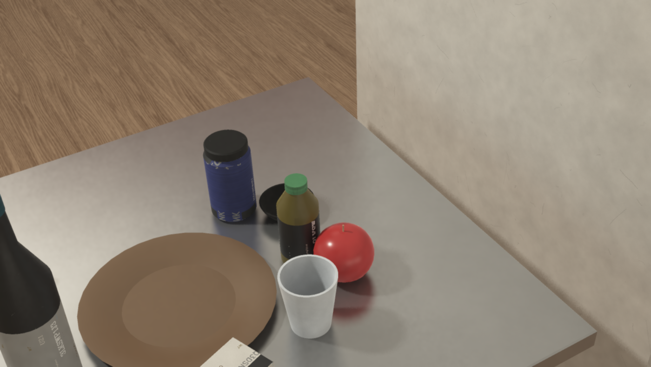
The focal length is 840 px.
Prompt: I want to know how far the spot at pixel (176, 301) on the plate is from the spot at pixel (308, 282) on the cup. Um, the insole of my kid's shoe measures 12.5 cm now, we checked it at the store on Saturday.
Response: The distance from the spot at pixel (176, 301) on the plate to the spot at pixel (308, 282) on the cup is 18.3 cm.

